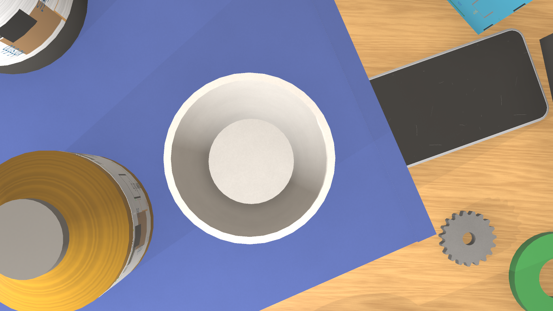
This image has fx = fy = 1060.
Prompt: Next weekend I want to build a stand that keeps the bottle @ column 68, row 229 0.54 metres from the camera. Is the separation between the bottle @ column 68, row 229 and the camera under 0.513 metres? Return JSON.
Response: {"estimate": true}

